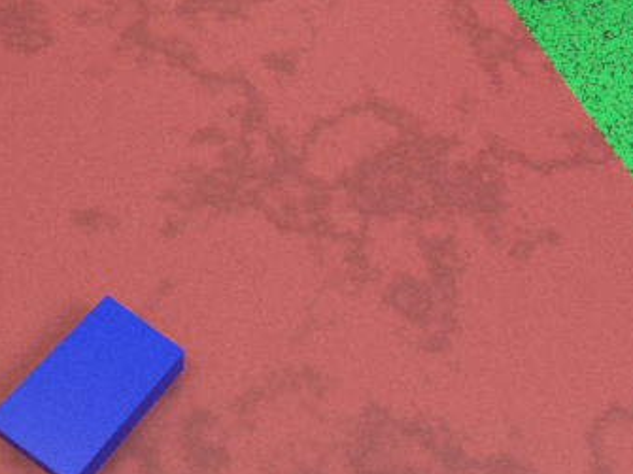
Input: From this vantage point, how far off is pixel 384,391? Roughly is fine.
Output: 13 inches.
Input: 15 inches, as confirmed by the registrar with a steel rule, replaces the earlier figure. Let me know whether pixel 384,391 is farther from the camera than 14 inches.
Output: Yes.
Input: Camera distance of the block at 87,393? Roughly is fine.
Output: 13 inches.
